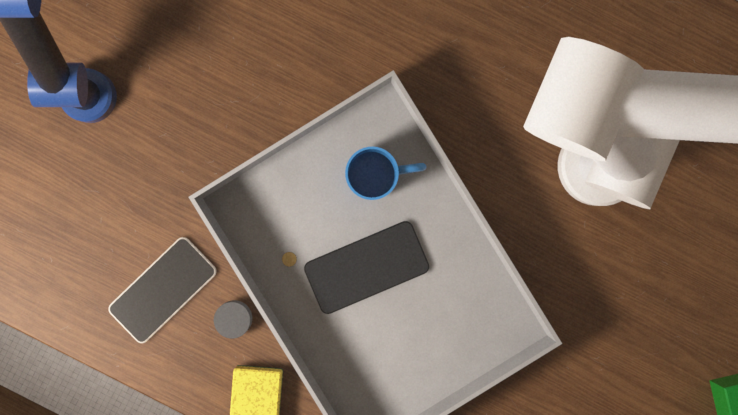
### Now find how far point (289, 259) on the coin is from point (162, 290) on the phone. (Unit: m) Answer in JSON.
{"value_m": 0.17}

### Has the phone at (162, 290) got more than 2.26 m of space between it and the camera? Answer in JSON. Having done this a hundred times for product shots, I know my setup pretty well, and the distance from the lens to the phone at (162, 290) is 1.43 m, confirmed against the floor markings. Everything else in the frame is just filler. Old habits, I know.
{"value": false}

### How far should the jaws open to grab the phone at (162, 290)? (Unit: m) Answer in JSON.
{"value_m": 0.07}

